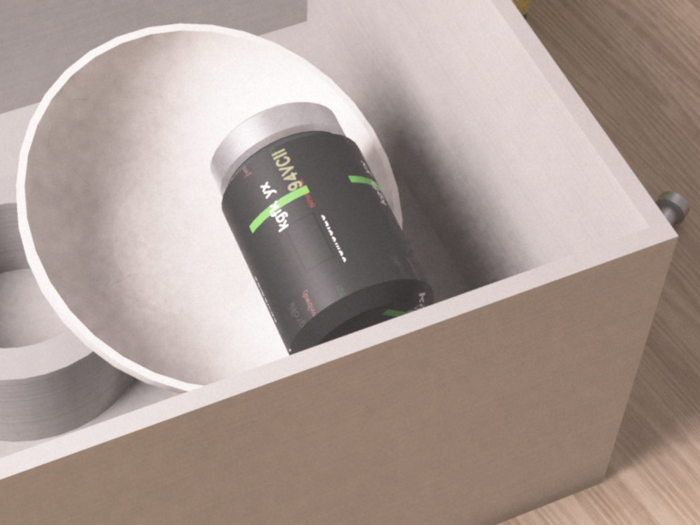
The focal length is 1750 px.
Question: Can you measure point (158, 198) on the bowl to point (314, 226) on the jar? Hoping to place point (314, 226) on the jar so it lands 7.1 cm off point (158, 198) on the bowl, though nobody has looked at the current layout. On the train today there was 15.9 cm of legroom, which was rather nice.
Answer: 11.2 cm

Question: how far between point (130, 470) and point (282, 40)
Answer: 36.6 cm

